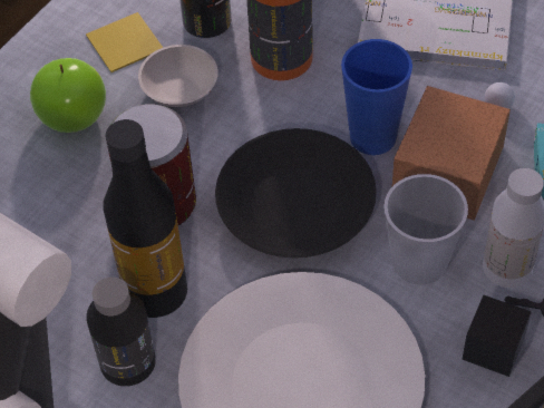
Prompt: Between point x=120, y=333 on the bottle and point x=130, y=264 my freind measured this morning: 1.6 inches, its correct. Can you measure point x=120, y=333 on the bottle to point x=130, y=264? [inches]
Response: 1.6 inches

